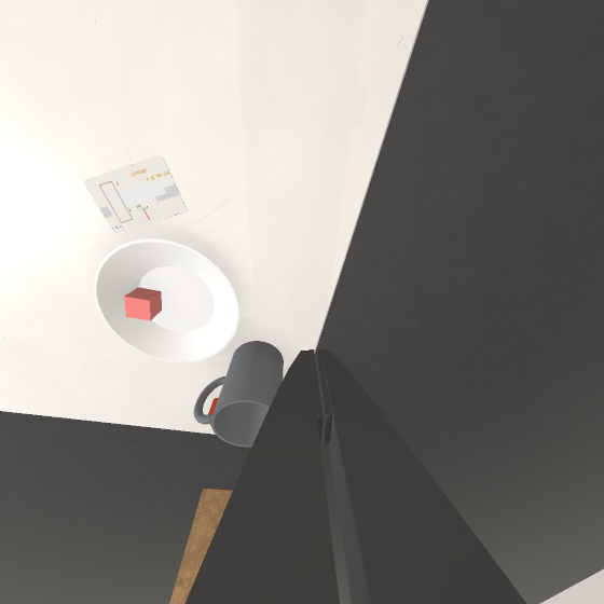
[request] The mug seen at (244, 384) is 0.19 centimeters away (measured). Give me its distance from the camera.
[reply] 0.19 centimeters can't be right. It looks like about 25.6 centimeters.
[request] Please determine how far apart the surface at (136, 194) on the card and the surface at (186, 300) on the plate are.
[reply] Estimated: 12.2 centimeters.
